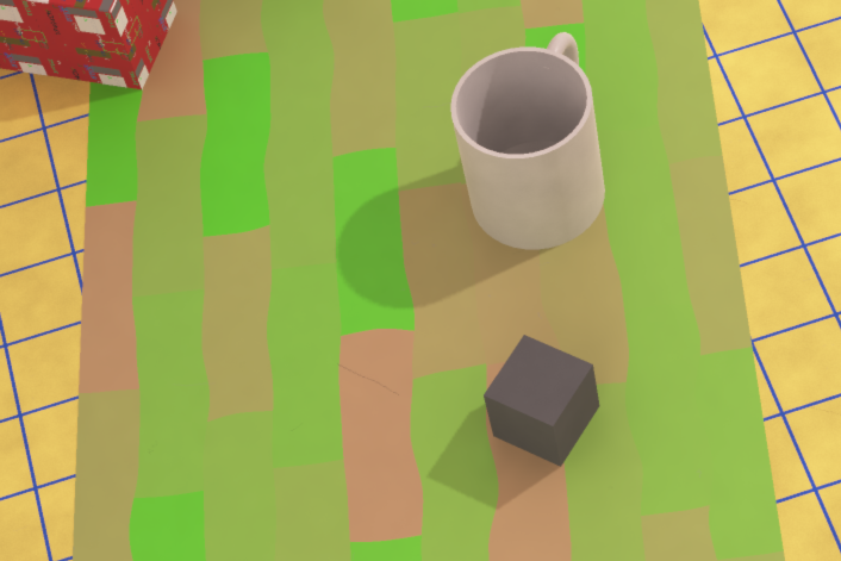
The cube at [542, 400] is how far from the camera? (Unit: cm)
124 centimetres
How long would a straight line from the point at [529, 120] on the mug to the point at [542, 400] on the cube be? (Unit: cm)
21 centimetres
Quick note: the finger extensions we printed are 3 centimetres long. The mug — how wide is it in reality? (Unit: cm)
8 centimetres
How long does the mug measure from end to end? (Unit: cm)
12 centimetres
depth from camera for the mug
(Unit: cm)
137 centimetres
